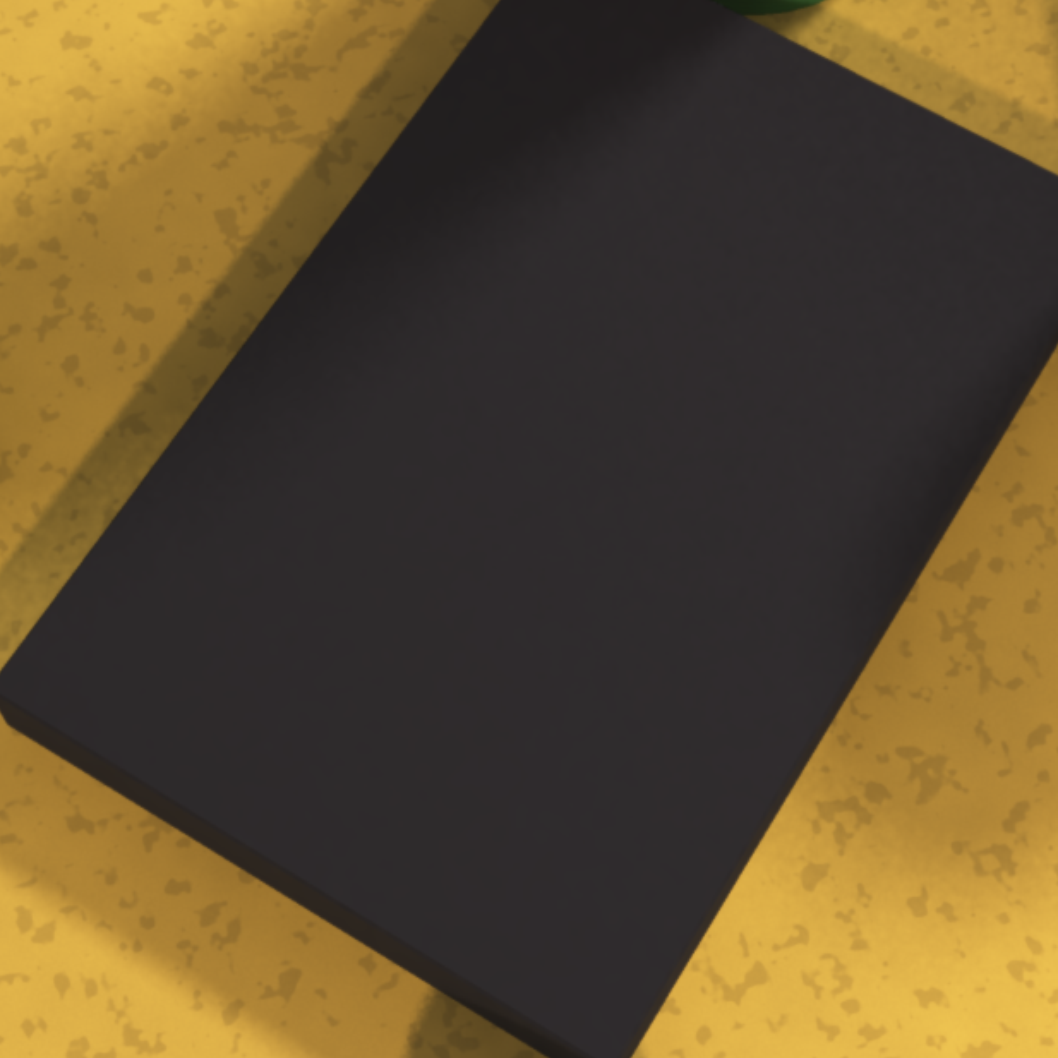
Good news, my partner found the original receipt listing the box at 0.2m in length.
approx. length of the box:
0.2m
